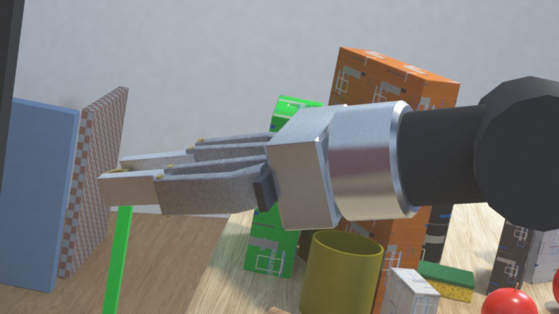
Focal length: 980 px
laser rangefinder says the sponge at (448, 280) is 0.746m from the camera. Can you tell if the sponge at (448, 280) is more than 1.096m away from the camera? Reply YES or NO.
NO.
